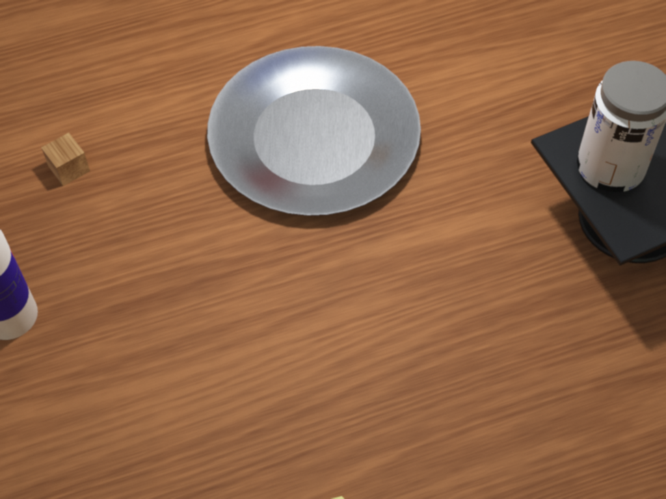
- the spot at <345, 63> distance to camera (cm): 137.9
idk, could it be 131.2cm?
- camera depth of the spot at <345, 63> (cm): 137.9
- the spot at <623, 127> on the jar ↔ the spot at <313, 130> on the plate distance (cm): 39.8
